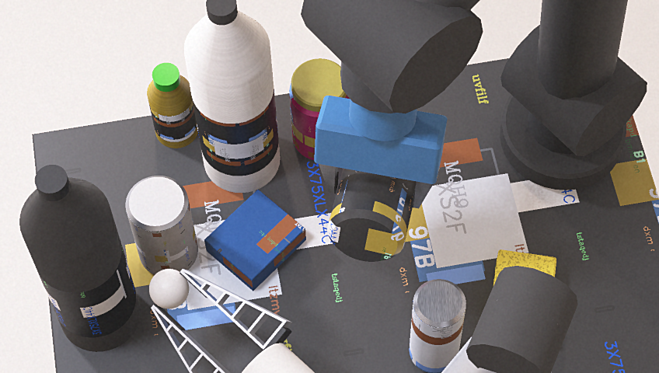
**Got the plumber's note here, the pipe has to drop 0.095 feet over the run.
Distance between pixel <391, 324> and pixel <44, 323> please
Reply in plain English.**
Roughly 3.4 feet.

